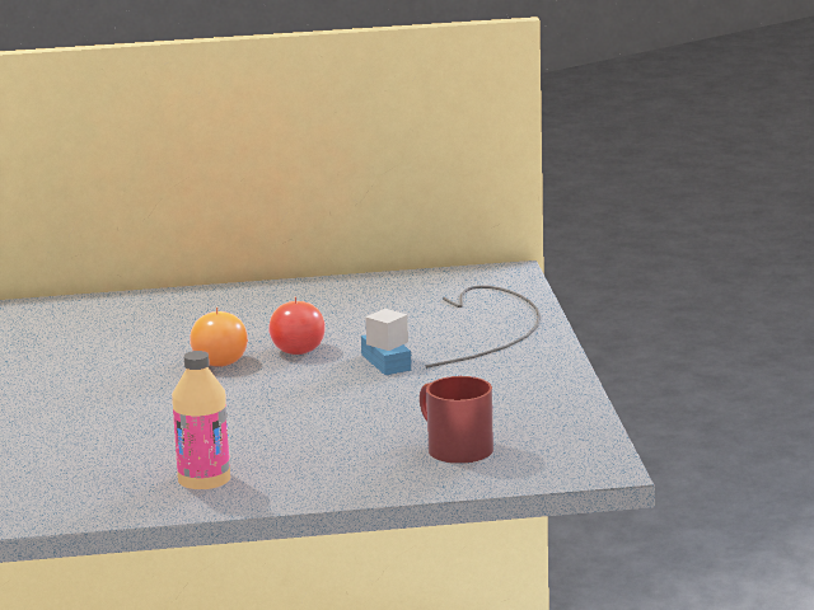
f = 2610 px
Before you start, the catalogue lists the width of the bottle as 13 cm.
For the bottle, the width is 13 cm.
